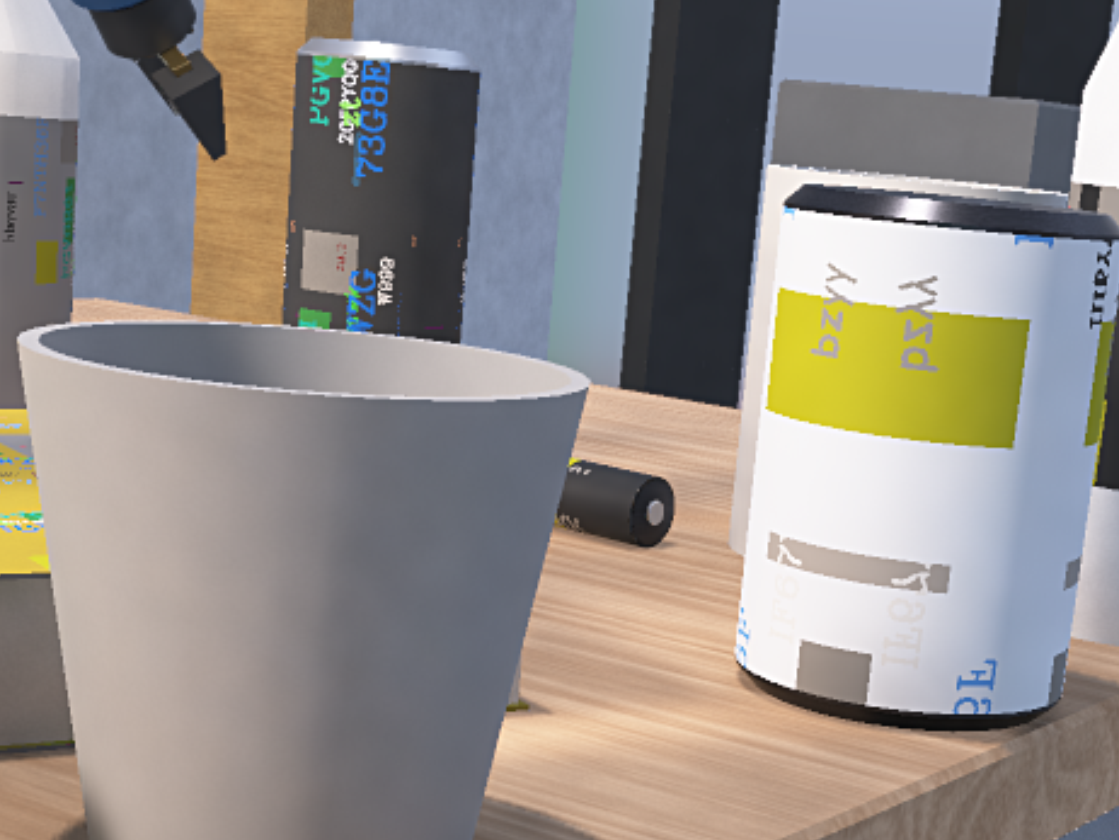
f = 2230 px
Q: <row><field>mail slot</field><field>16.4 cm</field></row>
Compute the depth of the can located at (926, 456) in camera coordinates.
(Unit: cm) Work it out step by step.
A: Physical size ~ 7.1 cm
Edge pixels: (758, 443), (1090, 479)
Size in the image = sqrt((1090 - 758)**2 + (479 - 443)**2) = 334 px
Distance from the camera = focal length * physical size / size in the image = 2230 * 7.1 / 334 = 47.4 cm
